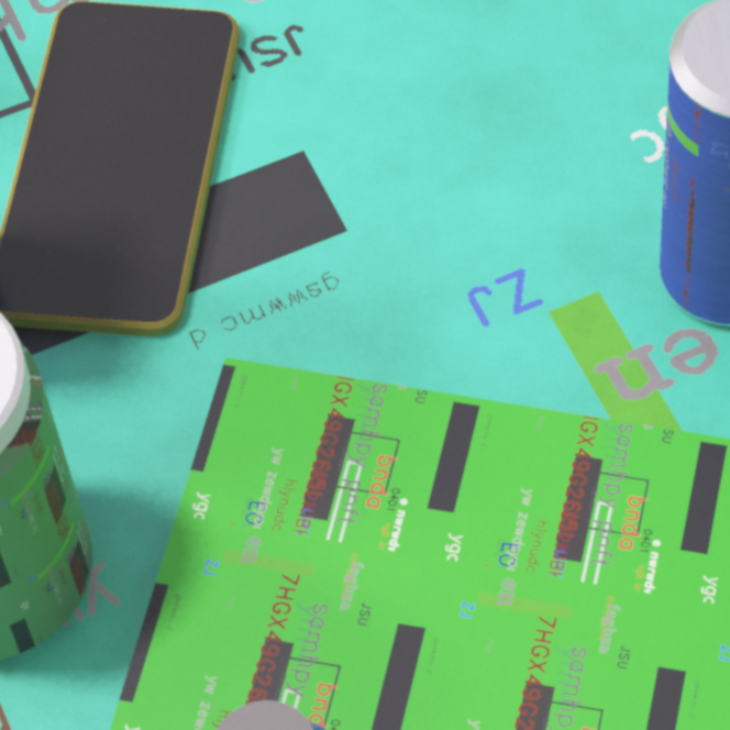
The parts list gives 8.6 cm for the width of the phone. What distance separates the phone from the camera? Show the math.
Physical span ≈ 8.6 cm (as stated)
Endpoints: (21, 149), (209, 187)
Span in the image = √((209 − 21)² + (187 − 149)²) = 192 px
Focal length ≈ 2690 px
Distance from the camera = focal length × physical span ÷ span in the image = 2690 × 8.6 ÷ 192 = 120.5 cm
